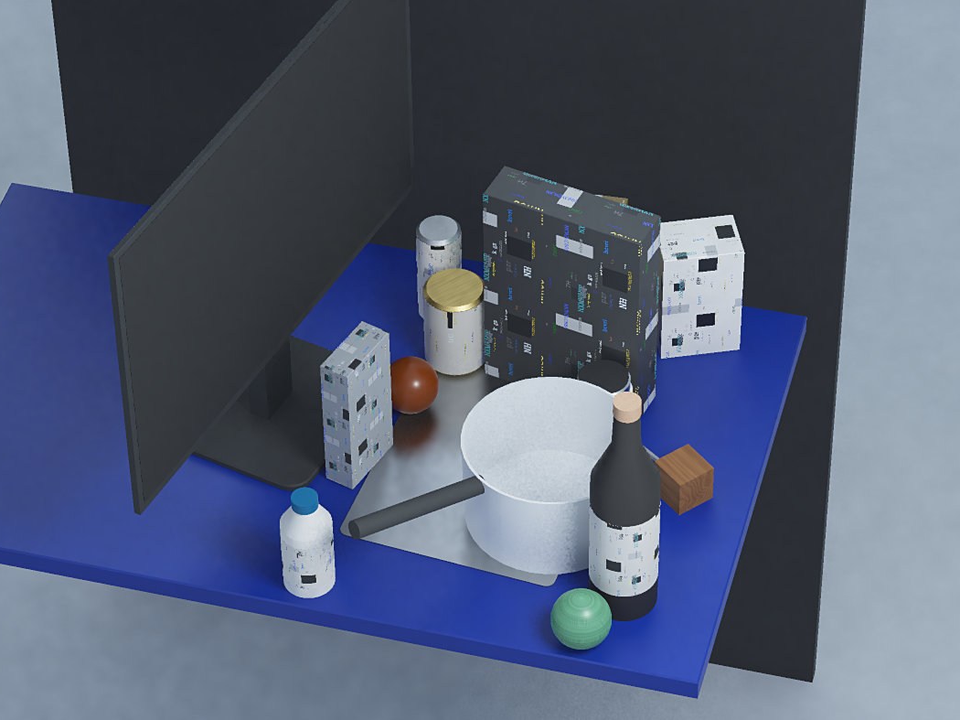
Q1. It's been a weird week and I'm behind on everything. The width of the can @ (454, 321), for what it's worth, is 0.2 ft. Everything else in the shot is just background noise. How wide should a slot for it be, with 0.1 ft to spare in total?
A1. 0.3 ft

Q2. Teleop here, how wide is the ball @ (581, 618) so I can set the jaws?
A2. Approximately 0.2 ft

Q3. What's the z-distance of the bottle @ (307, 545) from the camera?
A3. Approximately 11.8 ft

